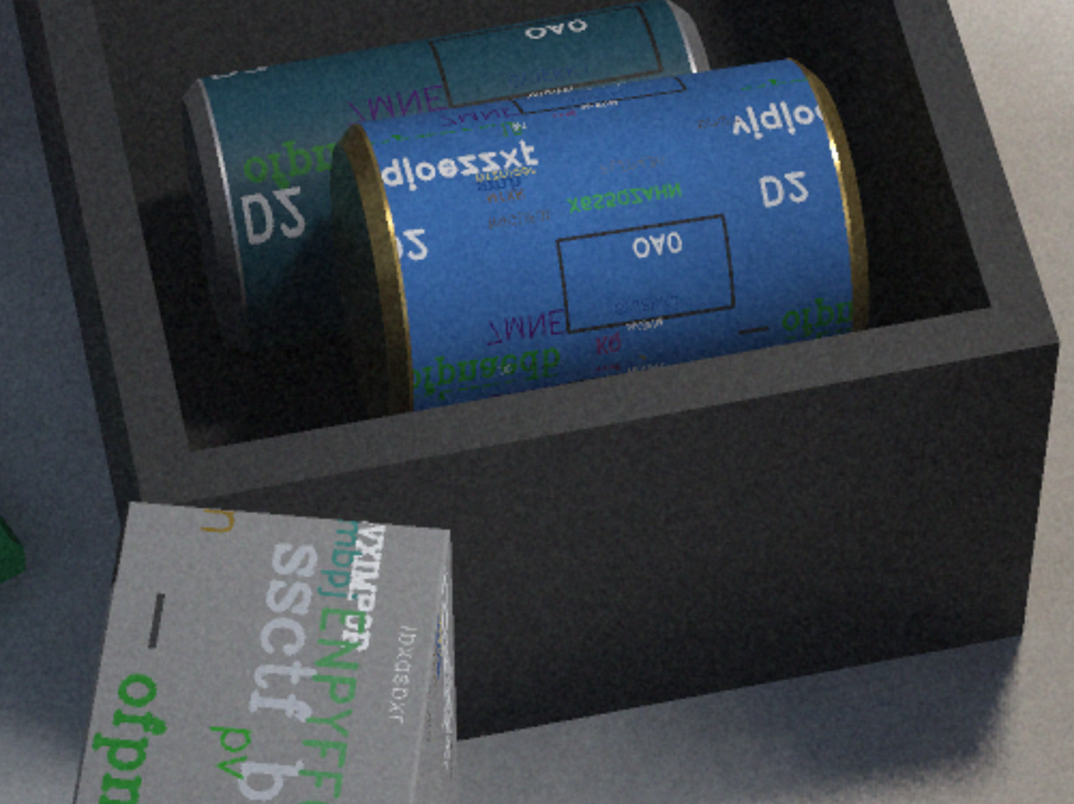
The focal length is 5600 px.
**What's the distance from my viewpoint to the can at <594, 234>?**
around 123 cm

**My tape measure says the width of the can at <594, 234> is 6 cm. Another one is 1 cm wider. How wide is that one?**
7 cm

